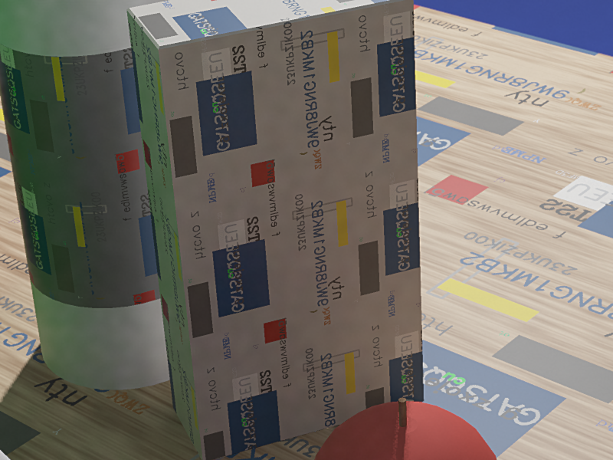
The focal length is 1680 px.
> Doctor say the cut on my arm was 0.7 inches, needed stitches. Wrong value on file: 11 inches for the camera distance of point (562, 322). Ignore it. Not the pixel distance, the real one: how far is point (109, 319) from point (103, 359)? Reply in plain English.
Between point (109, 319) and point (103, 359), the distance is 0.8 inches.
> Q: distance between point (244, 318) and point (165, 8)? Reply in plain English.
The segment joining point (244, 318) and point (165, 8) has a length of 4.7 inches.
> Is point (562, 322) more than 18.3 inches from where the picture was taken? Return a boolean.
True
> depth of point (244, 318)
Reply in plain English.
Seen from the camera, point (244, 318) lies at a depth of 24.6 inches.
